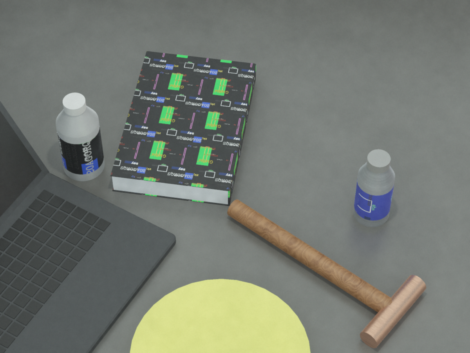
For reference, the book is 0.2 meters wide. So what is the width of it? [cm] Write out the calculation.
Physical size = 20.0 cm (your figure)
No estimate is needed, so the answer is 20.0 cm.
